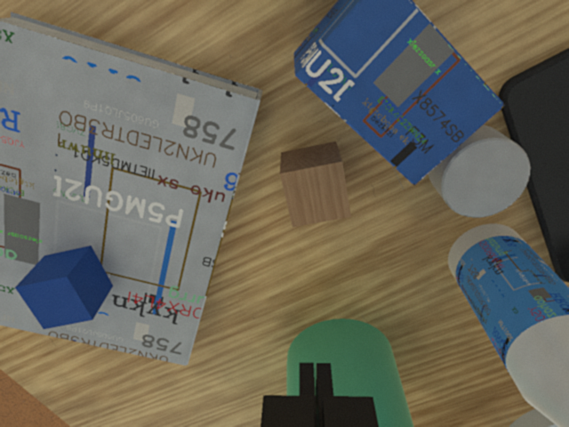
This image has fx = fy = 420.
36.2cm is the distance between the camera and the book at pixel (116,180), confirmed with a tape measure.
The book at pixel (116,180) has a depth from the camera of 36.2cm.
